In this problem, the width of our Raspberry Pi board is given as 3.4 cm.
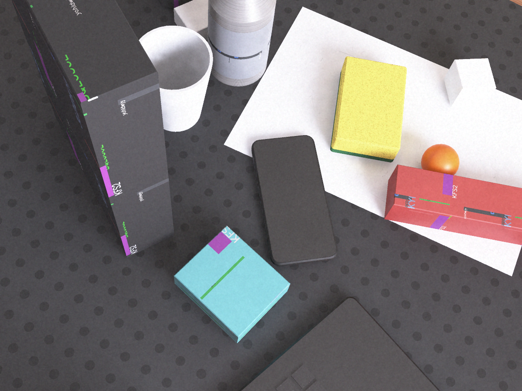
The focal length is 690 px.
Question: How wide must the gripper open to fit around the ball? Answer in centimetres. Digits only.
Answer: 3.8

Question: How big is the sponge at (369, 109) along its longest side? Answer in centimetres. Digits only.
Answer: 11.2

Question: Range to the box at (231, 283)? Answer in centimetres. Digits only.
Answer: 65.4

